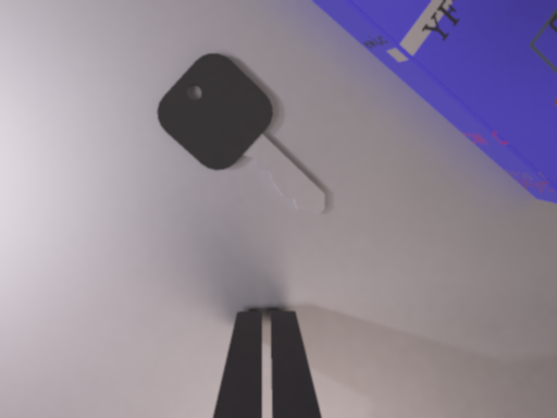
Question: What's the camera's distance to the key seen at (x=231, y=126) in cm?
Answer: ~13.9 cm.

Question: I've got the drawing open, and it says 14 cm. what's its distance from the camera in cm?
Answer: 14 cm.

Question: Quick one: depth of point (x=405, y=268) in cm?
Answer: ~16.2 cm.

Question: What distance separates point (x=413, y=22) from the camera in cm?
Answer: ~13.2 cm.

